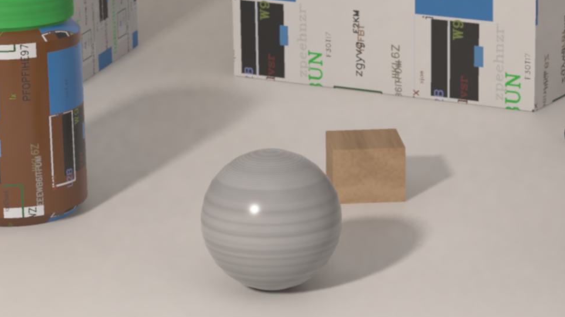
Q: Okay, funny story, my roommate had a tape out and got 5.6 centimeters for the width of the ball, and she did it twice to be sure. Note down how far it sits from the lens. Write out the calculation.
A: Actual span ≈ 5.6 cm (given)
Opposite edges: (200, 219), (341, 219)
Span in pixels = 341 − 200 = 141 px
Focal length ≈ 2160 px
Depth = focal length × actual span / span in pixels = 2160 × 5.6 / 141 = 85.8 cm
